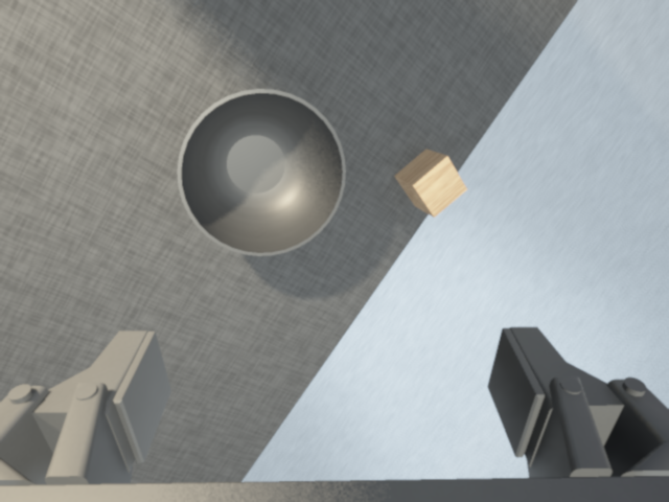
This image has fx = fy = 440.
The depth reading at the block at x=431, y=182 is 45.4 cm.
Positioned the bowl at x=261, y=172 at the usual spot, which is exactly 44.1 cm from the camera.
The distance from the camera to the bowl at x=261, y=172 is 44.1 cm.
